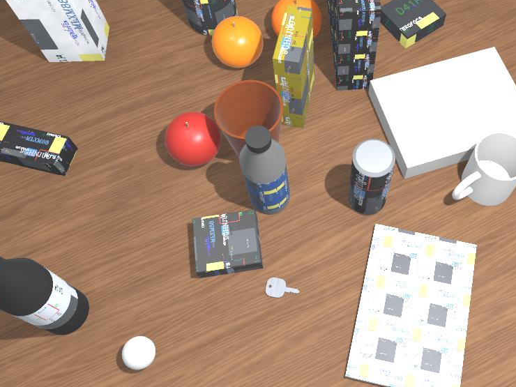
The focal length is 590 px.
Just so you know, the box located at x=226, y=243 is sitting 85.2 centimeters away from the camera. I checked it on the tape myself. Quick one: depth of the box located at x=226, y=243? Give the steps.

Depth ≈ 85.2 cm (as stated)
Answer: 85.2 cm
